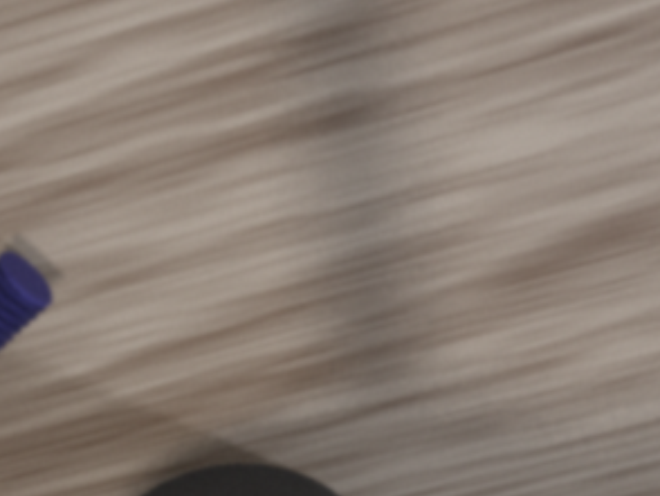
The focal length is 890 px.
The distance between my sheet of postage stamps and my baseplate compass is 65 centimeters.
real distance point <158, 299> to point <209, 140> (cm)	2.5
